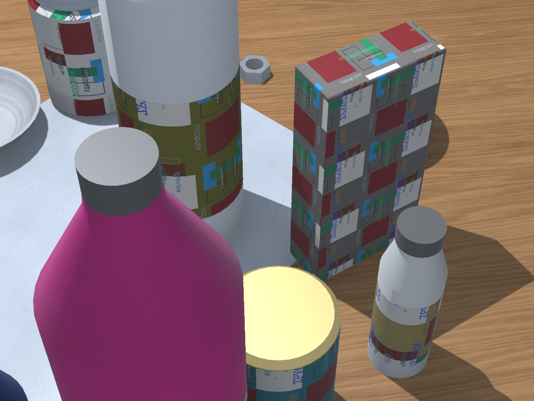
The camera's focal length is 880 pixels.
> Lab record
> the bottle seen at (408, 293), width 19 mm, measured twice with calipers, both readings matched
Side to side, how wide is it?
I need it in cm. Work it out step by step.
True span = 1.9 cm (as stated)
There's nothing to calculate: the width is 1.9 cm.
